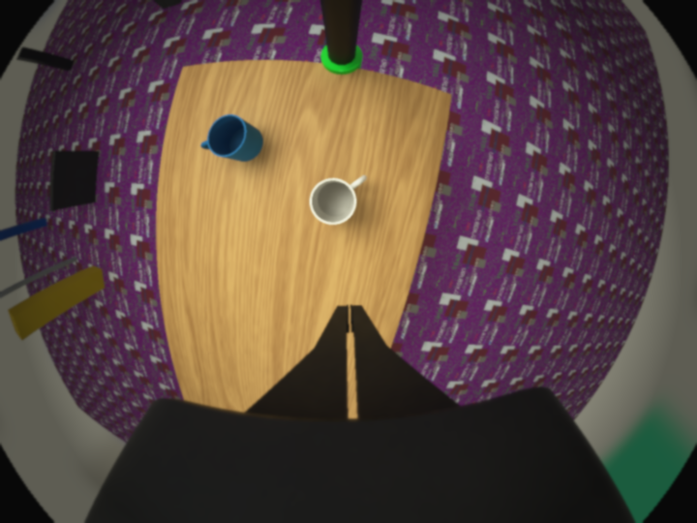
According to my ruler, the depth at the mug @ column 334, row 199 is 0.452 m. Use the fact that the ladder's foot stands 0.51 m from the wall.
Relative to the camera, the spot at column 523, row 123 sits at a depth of 0.935 m.
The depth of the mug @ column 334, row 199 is 0.452 m.
